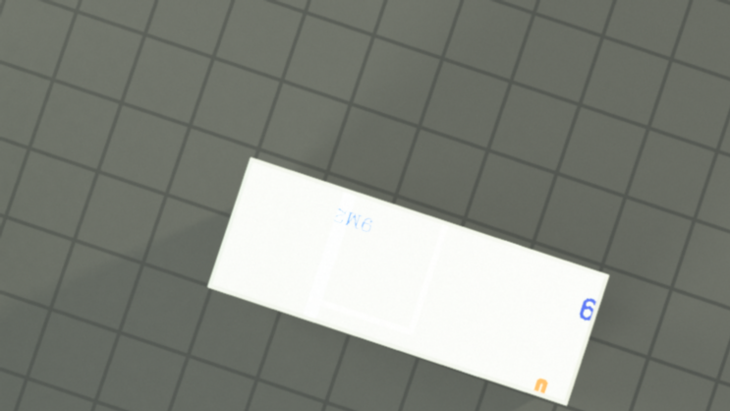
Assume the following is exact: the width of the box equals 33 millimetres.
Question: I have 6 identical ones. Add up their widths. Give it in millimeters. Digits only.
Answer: 198

